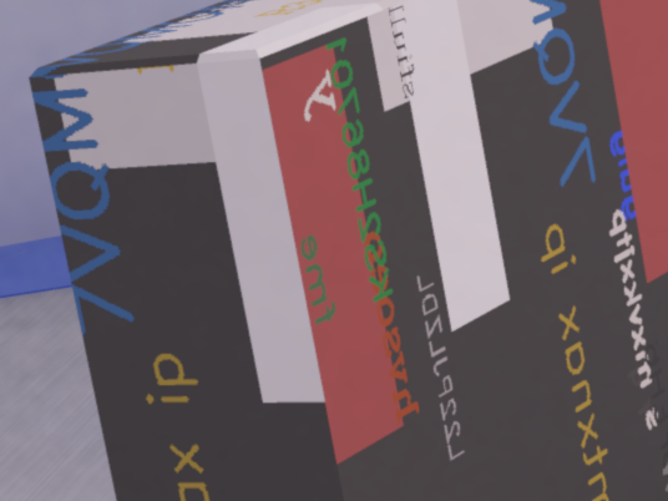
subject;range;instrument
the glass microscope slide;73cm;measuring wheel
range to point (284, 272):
34cm
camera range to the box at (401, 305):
35cm
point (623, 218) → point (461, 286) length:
4cm
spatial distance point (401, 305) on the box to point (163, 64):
4cm
